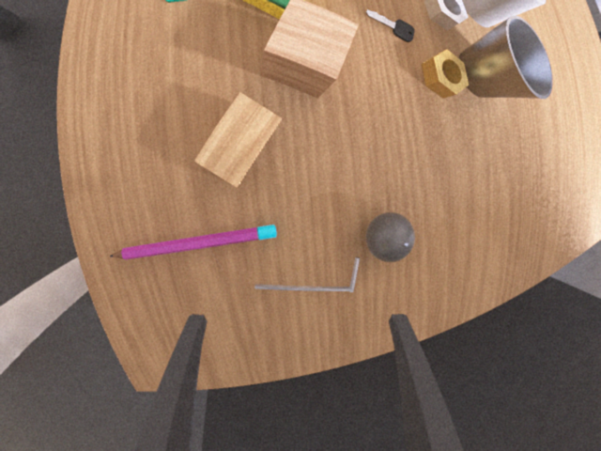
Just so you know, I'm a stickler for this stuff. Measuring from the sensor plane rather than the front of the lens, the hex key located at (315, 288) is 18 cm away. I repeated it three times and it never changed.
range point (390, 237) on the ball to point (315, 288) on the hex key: 6.3 cm
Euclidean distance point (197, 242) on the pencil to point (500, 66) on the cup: 23.6 cm
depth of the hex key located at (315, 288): 18 cm
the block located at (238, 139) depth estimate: 12.7 cm
